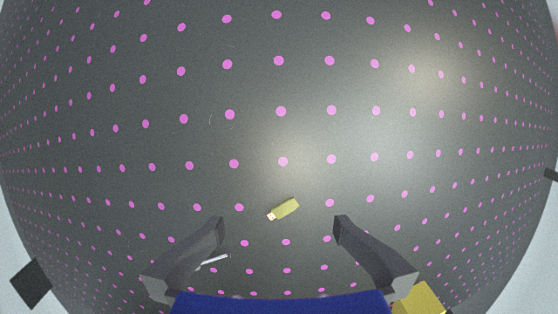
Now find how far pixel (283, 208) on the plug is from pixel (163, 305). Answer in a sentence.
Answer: It's about 28.6 centimetres.
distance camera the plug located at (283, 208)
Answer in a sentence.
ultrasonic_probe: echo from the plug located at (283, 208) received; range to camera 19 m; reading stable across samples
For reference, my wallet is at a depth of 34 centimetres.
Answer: I think there's been a mix-up: it looks like 19.1 centimetres, not 19 m.
